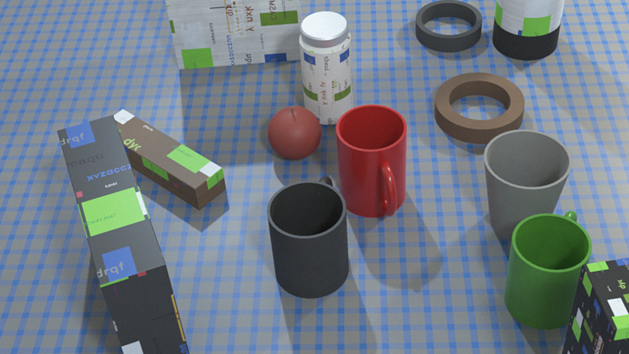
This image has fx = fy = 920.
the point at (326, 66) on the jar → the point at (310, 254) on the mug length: 27cm
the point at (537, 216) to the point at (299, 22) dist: 46cm
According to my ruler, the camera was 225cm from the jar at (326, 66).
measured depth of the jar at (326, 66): 225cm
